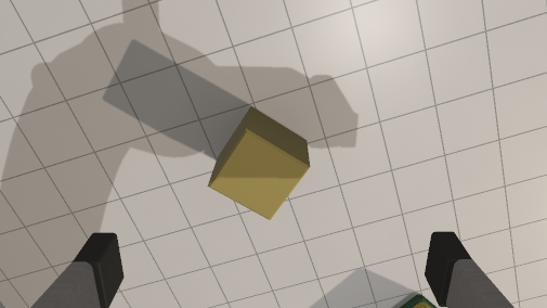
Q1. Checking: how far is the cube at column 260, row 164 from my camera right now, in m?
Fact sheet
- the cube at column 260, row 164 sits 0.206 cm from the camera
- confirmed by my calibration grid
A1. I think there's been a mix-up: it looks like 0.206 m, not 0.206 cm.

